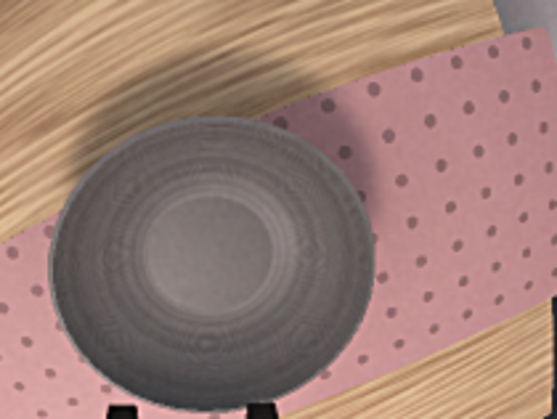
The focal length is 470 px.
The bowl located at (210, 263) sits 29.1 centimetres from the camera.
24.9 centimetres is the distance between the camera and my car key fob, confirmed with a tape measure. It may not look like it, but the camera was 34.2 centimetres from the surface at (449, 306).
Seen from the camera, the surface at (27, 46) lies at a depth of 23.5 centimetres.
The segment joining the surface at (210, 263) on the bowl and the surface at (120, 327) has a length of 7 centimetres.
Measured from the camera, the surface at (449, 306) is 34.2 centimetres away.
